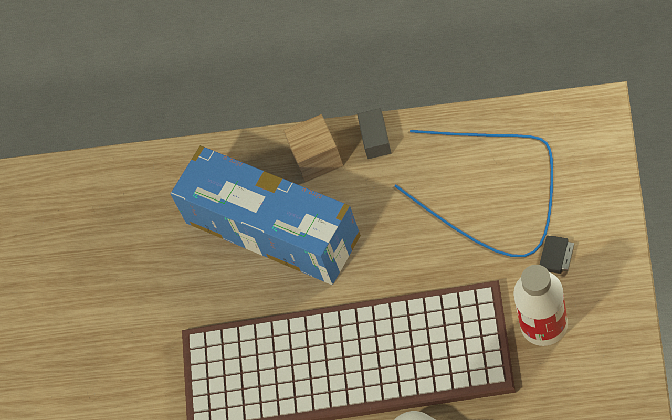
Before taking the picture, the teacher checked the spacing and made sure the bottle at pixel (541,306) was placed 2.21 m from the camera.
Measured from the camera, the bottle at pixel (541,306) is 2.21 m away.
